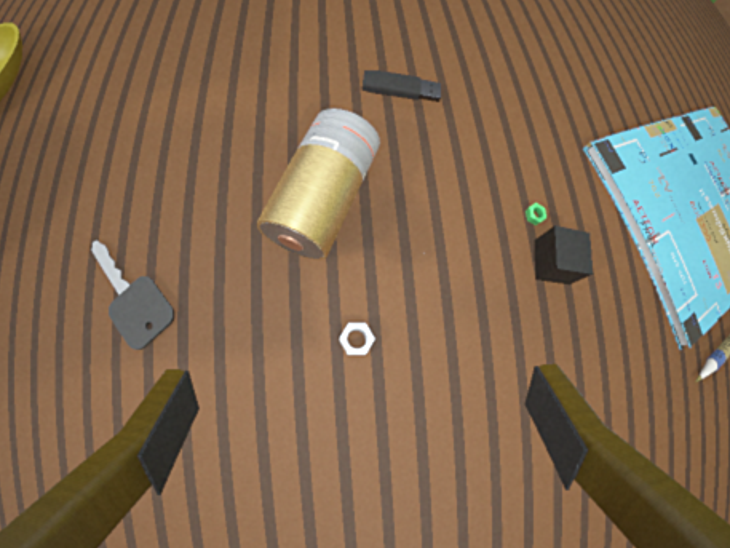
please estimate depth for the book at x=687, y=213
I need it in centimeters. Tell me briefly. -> Looks like 21.3 centimetres.
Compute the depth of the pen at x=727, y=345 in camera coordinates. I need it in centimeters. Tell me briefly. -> 19.2 centimetres.
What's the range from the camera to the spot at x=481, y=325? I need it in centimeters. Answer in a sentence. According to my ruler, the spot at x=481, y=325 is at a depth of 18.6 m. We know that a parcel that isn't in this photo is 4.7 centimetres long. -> 18.6 m can't be right. It looks like about 18.6 centimetres.
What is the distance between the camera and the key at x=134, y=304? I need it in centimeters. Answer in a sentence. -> Its depth is about 16.7 centimetres.
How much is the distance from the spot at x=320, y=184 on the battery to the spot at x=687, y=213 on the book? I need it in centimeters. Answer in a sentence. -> I get 24 centimetres.
